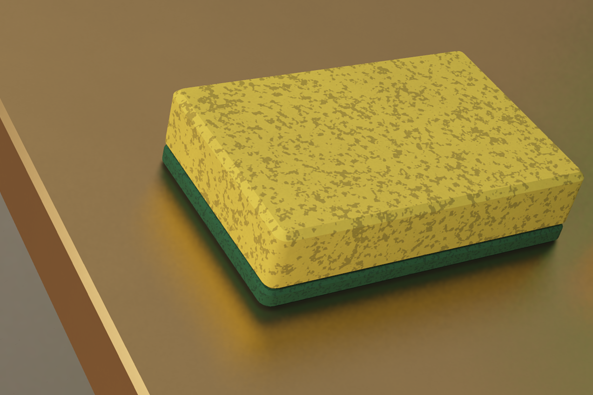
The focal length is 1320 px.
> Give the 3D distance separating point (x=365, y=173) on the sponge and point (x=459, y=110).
52 mm
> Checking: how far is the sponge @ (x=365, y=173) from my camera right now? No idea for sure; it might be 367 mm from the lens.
382 mm
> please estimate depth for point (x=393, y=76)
426 mm
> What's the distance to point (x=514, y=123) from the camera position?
419 mm
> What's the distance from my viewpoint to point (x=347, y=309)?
376 mm
